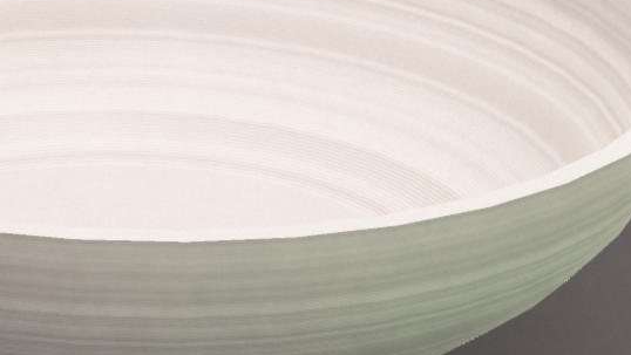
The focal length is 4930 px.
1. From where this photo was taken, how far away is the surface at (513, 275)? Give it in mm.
528 mm
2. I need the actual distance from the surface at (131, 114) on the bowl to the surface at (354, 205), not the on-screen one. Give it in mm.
34 mm
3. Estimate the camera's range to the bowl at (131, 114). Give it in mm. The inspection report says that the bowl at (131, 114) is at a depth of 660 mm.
660 mm
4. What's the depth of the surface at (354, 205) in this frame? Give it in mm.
643 mm
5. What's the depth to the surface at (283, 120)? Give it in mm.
658 mm
